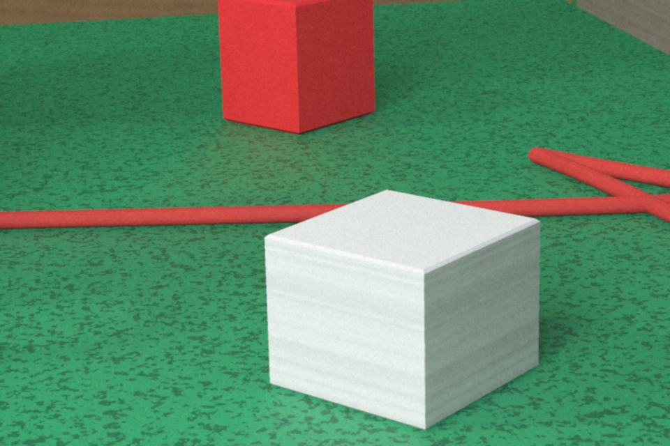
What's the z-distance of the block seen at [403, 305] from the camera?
337 millimeters
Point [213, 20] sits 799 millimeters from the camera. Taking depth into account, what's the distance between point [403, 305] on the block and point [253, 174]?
203 millimeters
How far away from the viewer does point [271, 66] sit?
580 millimeters
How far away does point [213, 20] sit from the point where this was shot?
799 millimeters
